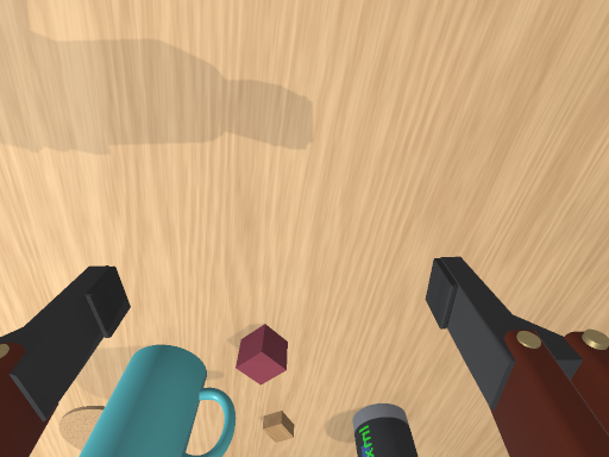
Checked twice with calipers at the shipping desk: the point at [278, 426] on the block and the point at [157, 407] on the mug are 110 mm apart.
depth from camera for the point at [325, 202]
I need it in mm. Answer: 176
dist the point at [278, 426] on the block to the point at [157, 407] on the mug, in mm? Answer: 110
